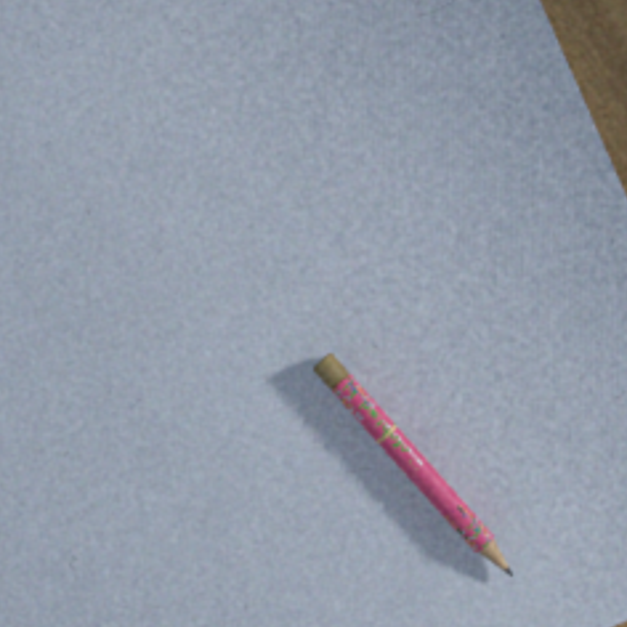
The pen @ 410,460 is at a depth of 36 cm.
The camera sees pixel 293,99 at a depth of 37 cm.
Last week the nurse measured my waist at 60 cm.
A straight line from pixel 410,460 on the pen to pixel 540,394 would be 6 cm long.
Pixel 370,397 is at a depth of 36 cm.
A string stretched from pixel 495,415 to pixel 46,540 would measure 19 cm.
